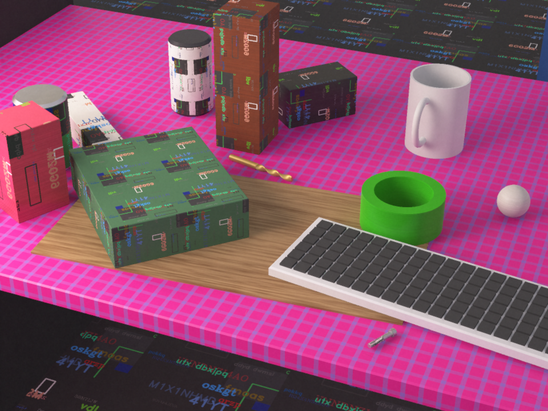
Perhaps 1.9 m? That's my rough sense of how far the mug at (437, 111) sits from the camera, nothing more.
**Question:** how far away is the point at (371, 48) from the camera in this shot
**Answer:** Maybe 3.714 m.

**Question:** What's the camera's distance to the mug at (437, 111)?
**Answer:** Maybe 1.421 m.

